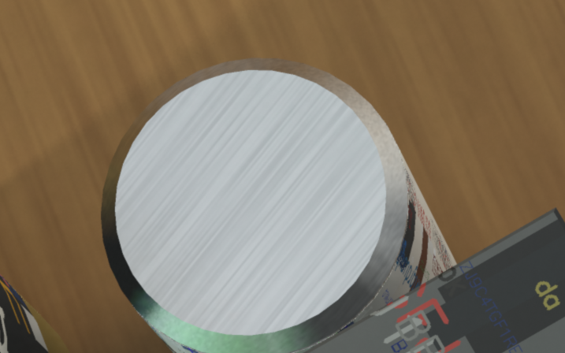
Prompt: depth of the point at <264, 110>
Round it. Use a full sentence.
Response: The depth at the point at <264, 110> is 75 centimetres.

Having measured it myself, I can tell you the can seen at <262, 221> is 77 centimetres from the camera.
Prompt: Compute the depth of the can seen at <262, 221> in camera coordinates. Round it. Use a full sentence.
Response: The range from the camera to the can seen at <262, 221> is 77 centimetres.

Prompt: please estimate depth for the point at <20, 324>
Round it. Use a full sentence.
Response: Measured from the camera, the point at <20, 324> is 83 centimetres away.

